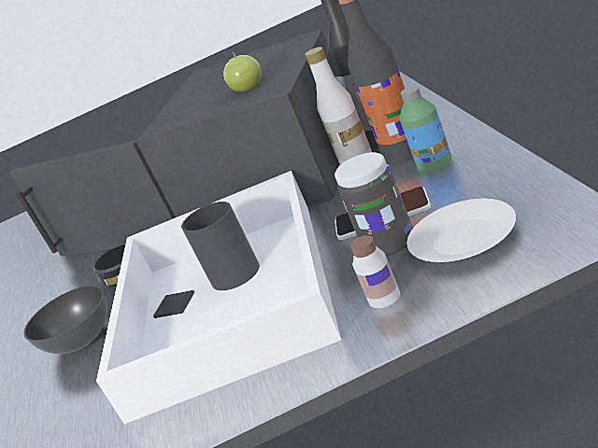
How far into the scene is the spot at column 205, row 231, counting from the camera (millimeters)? 1178
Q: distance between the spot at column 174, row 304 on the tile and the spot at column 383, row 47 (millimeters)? 529
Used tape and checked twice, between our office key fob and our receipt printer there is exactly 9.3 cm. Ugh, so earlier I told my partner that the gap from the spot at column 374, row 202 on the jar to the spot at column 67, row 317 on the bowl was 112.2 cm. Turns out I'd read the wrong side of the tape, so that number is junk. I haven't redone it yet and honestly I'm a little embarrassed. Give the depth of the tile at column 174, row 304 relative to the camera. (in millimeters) 1241
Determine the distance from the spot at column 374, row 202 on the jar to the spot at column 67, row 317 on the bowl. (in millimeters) 557
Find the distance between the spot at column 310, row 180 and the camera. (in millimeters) 1348
